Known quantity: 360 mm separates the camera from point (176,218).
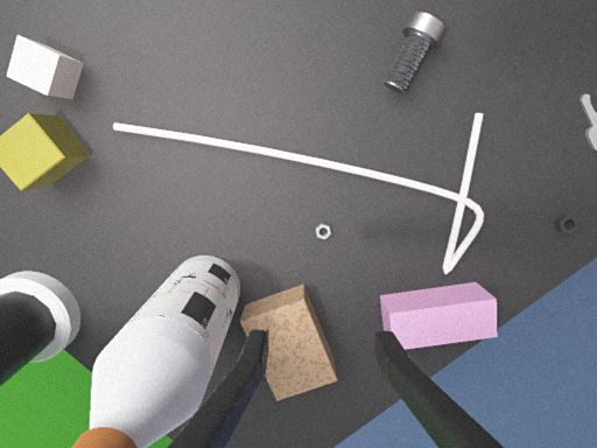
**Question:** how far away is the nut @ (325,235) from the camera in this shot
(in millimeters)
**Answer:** 358 mm

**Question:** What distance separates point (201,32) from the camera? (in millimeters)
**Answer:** 319 mm

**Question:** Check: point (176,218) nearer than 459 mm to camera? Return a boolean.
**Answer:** true

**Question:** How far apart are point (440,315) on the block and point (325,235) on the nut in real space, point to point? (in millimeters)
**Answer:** 135 mm

